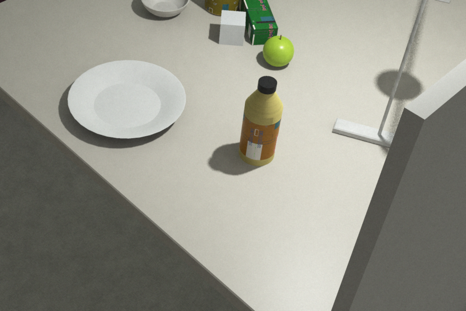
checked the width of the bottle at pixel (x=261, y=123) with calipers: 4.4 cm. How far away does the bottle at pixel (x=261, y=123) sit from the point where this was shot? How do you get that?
Real size = 4.4 cm (as stated)
Endpoints: (242, 117), (280, 124)
Apparent size = √((280 − 242)² + (124 − 117)²) = 39 px
Focal length ≈ 680 px
Distance = focal length × real size / apparent size = 680 × 4.4 / 39 = 76.7 cm
